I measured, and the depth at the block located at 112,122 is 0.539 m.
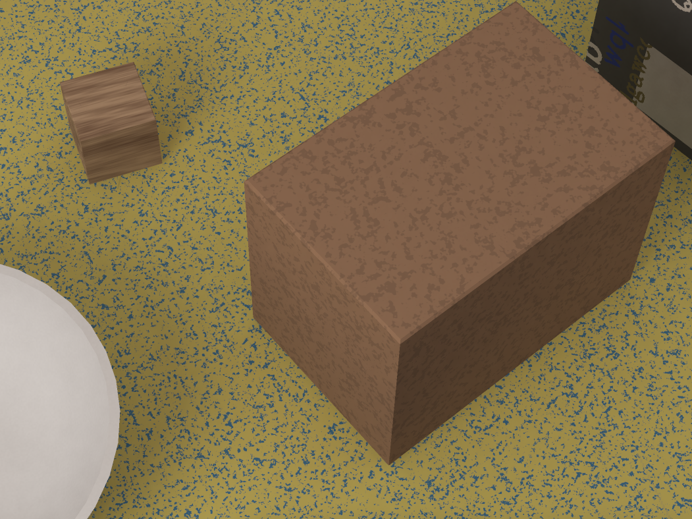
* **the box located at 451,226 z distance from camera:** 0.454 m
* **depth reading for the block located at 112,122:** 0.539 m
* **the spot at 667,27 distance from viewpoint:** 0.53 m
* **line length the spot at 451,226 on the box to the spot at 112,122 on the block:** 0.142 m
